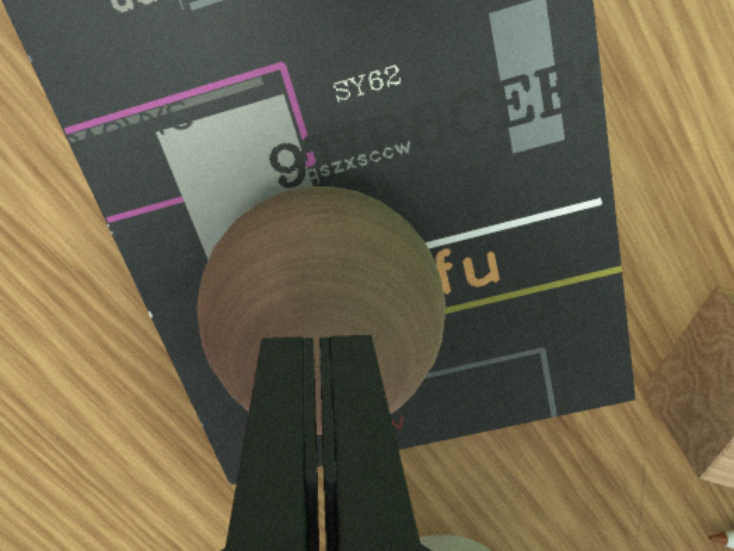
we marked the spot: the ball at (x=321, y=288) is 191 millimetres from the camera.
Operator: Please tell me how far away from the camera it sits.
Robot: 191 millimetres.
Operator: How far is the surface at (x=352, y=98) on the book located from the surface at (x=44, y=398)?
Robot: ~198 millimetres.
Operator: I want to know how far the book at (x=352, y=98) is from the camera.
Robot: ~235 millimetres.
